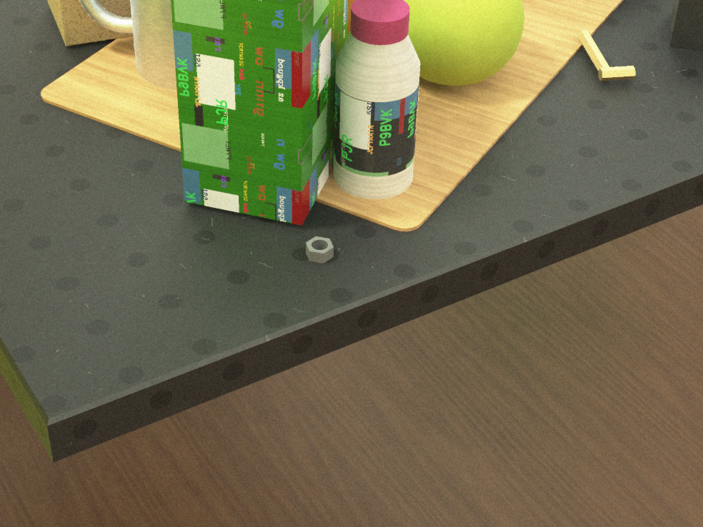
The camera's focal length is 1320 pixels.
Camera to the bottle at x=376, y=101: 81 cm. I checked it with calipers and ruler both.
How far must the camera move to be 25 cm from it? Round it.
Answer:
56 cm.
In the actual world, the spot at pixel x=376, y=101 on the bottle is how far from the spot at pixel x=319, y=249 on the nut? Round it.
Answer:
About 10 cm.
